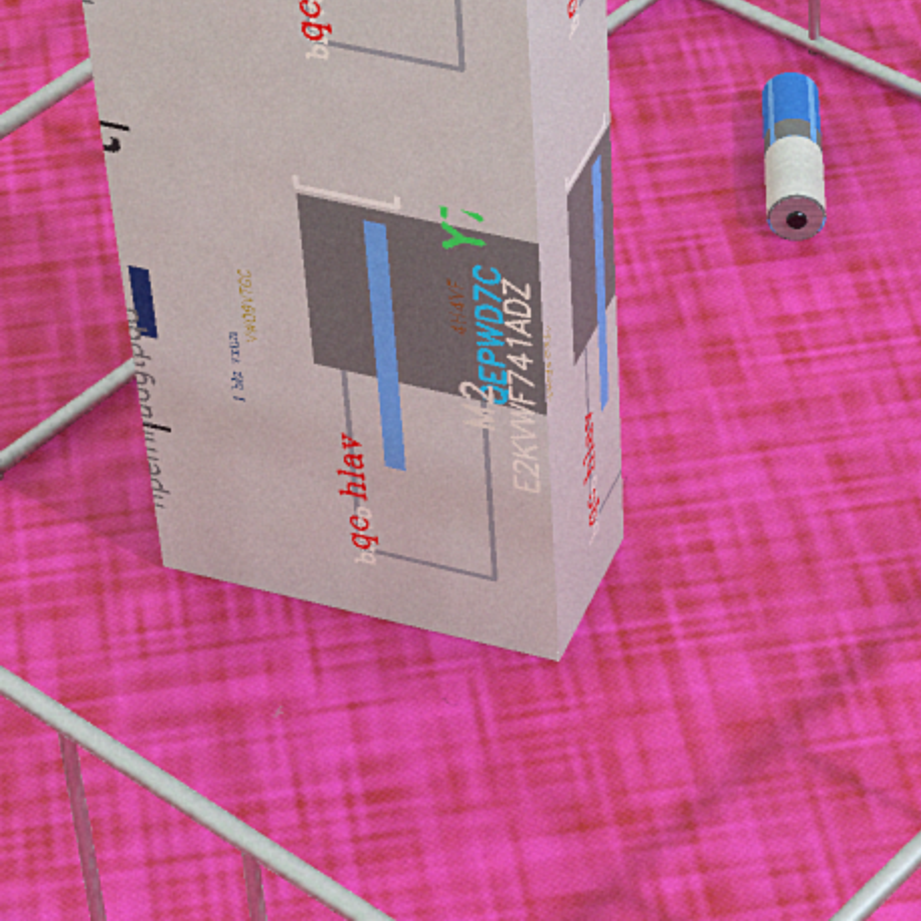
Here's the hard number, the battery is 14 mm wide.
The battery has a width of 14 mm.
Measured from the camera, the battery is 954 mm away.
